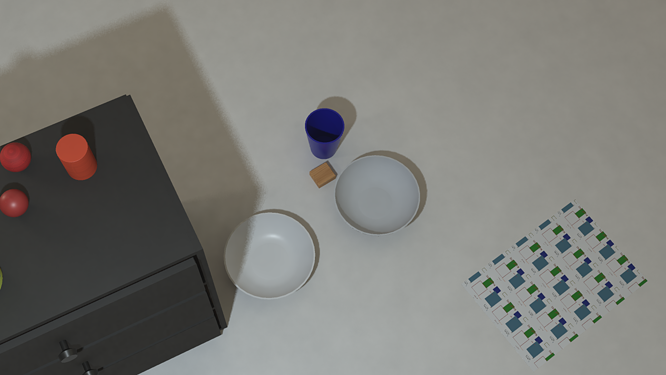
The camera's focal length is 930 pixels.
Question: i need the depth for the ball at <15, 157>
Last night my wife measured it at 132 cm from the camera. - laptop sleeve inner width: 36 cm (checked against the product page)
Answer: 132 cm.

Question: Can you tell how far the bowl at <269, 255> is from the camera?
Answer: Approx. 180 cm.

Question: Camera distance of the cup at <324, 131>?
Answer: Approx. 188 cm.

